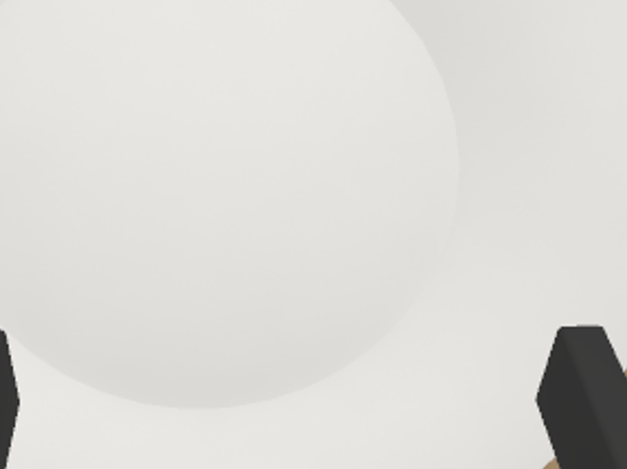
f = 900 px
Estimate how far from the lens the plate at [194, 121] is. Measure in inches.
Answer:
7.3 inches
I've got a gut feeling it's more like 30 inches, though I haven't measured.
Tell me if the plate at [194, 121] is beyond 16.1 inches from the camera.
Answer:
No
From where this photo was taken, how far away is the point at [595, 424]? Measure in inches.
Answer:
5.3 inches
